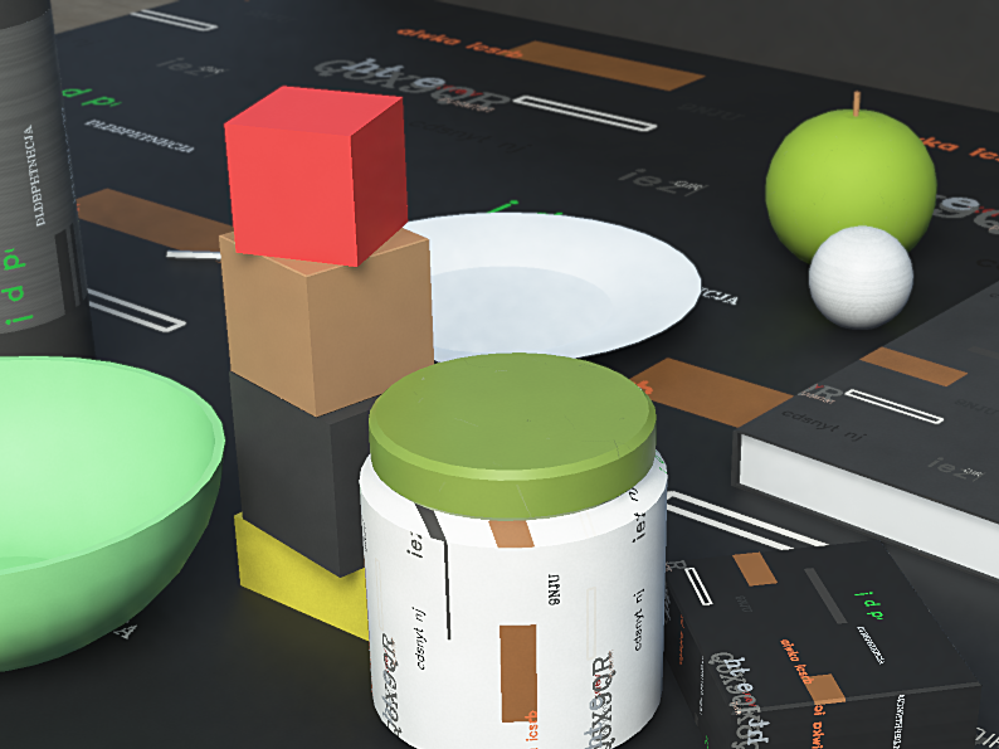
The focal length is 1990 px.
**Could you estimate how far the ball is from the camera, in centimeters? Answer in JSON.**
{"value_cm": 80.7}

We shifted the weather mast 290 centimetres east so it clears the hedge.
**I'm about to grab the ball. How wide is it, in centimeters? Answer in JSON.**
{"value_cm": 4.2}

